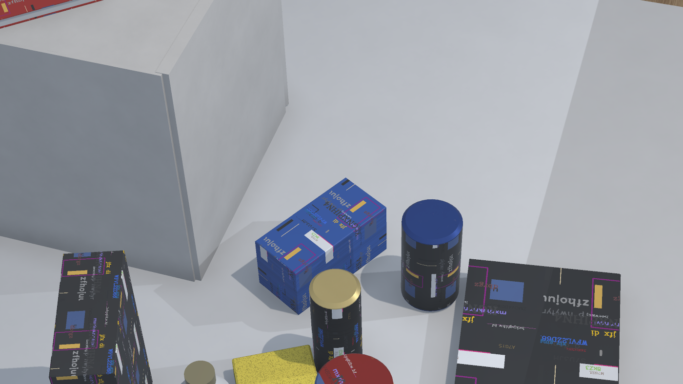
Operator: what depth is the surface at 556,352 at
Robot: 4.7 feet
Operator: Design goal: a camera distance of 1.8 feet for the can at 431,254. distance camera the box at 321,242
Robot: 4.9 feet
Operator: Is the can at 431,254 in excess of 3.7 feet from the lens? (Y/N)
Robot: Y
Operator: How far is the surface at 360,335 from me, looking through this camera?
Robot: 4.7 feet
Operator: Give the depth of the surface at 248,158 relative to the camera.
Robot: 5.4 feet
